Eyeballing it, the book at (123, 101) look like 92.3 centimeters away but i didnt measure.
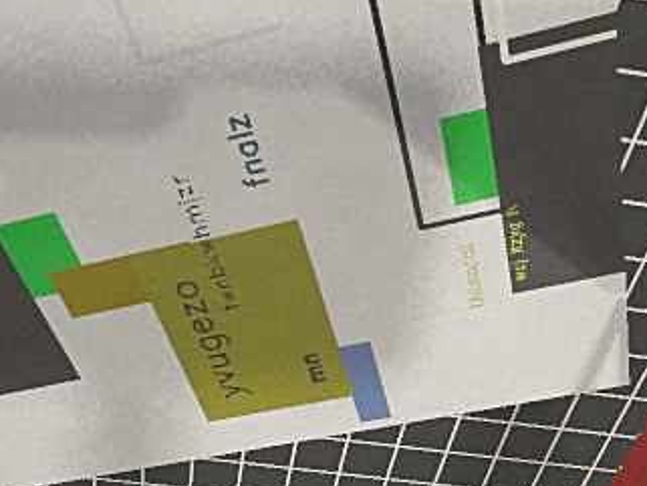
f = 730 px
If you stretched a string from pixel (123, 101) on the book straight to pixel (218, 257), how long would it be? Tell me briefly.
~2.7 centimeters

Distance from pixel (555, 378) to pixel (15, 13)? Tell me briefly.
About 10 centimeters, straight-line.

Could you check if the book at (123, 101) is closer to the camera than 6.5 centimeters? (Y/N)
N

